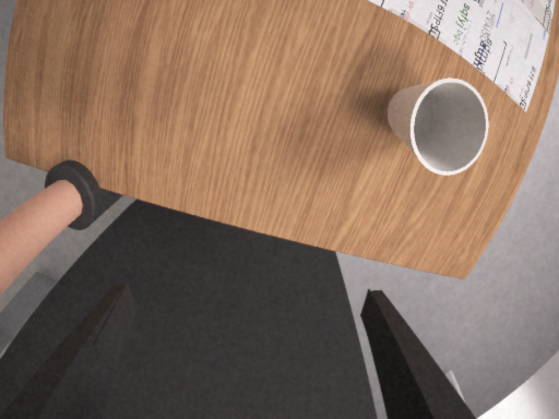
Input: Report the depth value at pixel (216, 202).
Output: The scene depth at pixel (216, 202) is 11.3 inches.
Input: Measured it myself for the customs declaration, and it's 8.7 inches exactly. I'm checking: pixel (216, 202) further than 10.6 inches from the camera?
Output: nope
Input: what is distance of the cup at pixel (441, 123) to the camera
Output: The range from the camera to the cup at pixel (441, 123) is 6.8 inches.
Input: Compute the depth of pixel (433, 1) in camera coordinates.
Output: The range from the camera to pixel (433, 1) is 5.6 inches.
